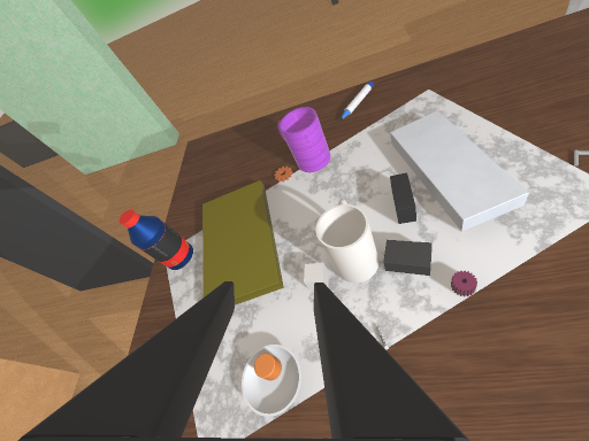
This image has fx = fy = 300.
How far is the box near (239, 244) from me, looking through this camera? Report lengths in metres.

Around 0.561 m

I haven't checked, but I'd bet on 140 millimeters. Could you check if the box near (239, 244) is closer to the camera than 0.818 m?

Yes

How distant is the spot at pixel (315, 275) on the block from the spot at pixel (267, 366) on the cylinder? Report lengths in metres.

Around 0.144 m

